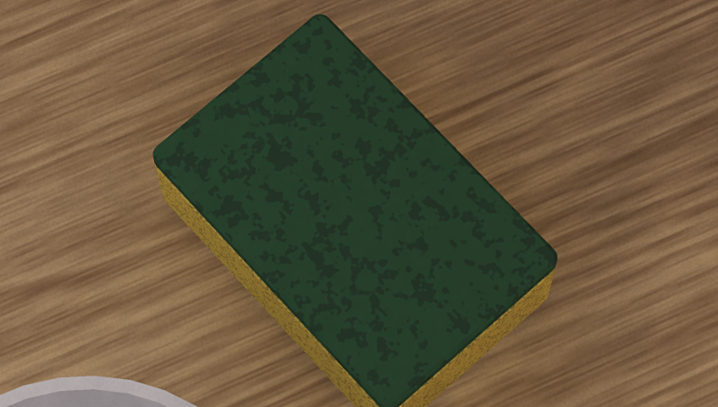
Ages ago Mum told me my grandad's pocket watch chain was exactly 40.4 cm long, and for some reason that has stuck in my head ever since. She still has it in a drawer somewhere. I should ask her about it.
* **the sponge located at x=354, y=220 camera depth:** 59.7 cm
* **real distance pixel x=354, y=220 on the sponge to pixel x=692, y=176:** 10 cm
